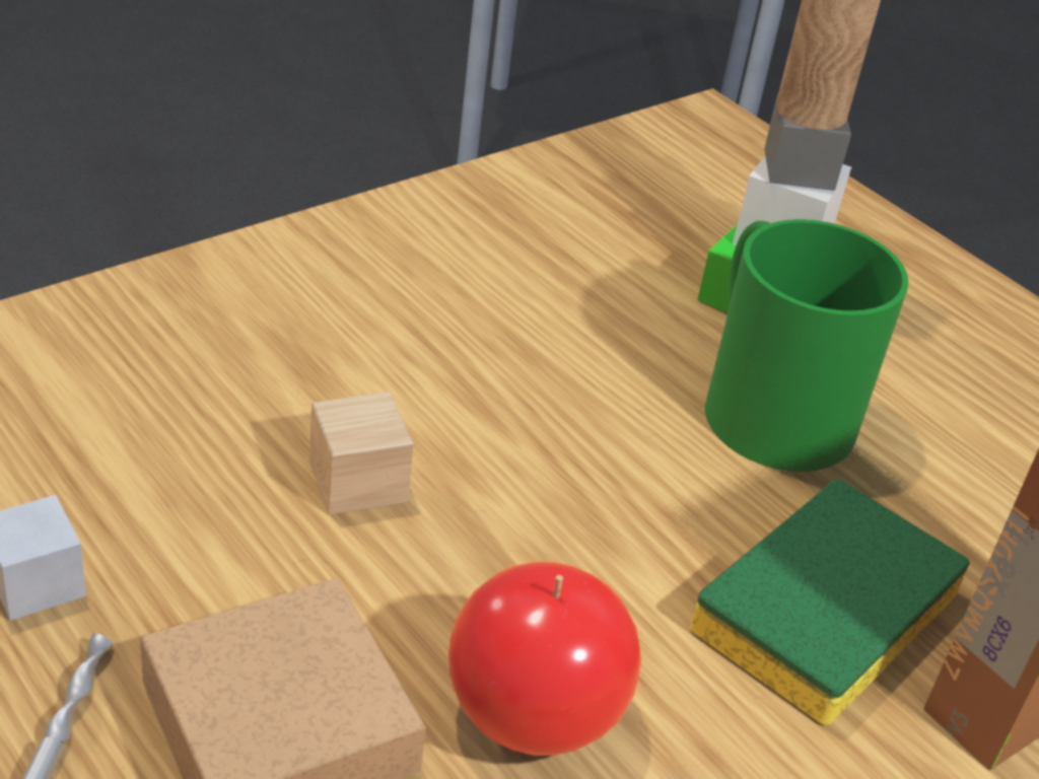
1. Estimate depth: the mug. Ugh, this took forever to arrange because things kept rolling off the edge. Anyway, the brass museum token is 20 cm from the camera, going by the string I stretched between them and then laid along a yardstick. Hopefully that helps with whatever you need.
70.9 cm
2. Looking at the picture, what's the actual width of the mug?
7.8 cm
